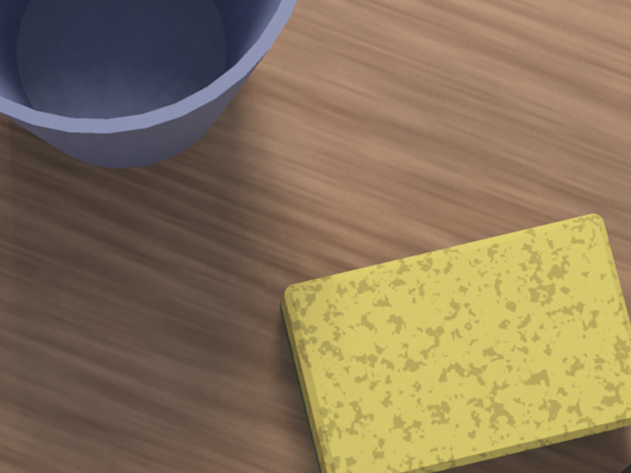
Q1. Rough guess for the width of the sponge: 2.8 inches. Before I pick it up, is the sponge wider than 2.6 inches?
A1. no

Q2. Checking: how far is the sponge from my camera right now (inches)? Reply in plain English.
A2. Depth: 15.8 inches.

